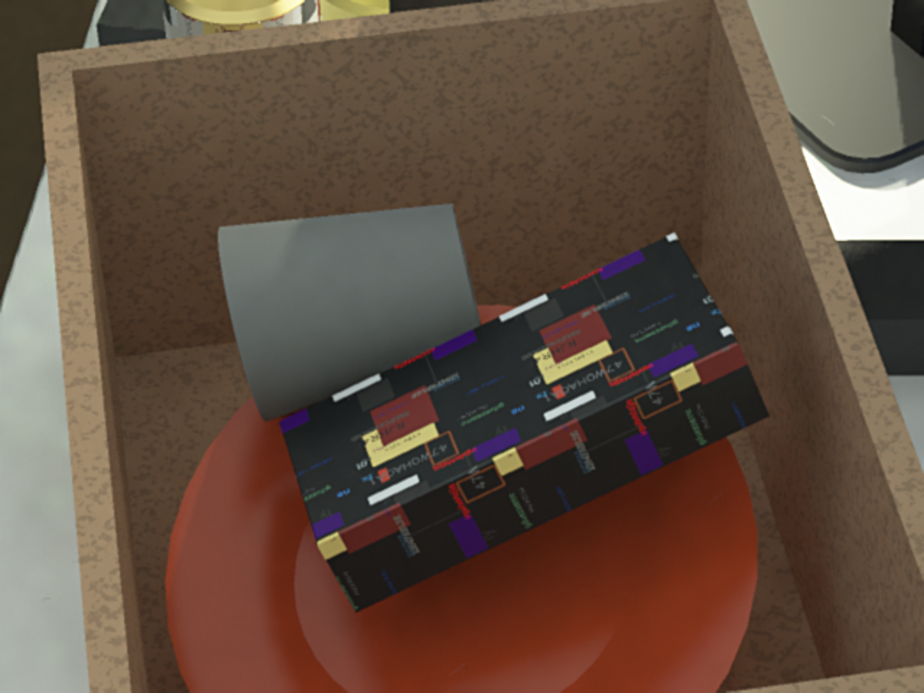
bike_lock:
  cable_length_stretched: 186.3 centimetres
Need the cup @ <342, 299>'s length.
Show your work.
Distance ≈ 112.8 cm
Edge pixels: (234, 326), (467, 271)
Apparent size = √((467 - 234)² + (326 - 271)²) = 239 px
Focal length ≈ 2910 px
True size = distance × apparent size / focal length = 112.8 × 239 / 2910 = 9.3 cm
